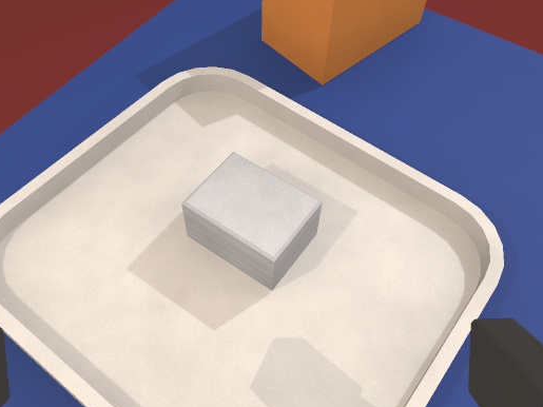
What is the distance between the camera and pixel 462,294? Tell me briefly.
About 0.25 metres.

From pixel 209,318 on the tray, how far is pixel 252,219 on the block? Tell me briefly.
Just about 0.047 metres.

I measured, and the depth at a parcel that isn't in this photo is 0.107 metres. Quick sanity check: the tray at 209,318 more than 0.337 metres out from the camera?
No

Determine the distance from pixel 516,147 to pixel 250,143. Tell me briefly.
0.146 metres

